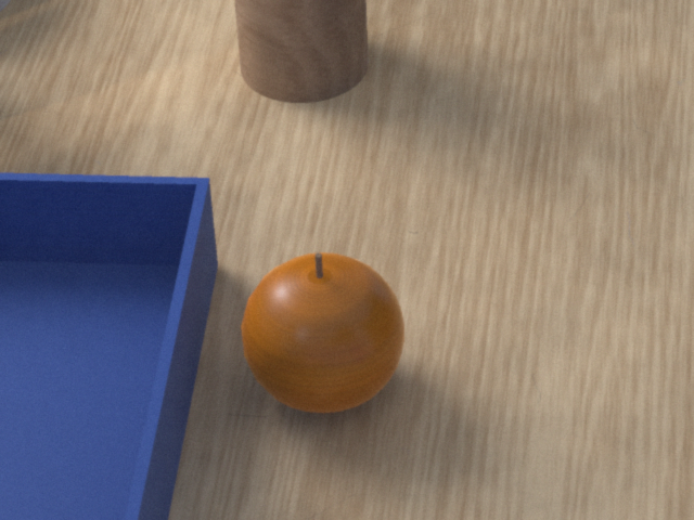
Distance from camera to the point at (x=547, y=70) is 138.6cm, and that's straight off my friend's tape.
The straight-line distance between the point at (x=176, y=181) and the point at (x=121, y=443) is 15.3cm.
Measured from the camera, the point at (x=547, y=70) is 138.6cm away.
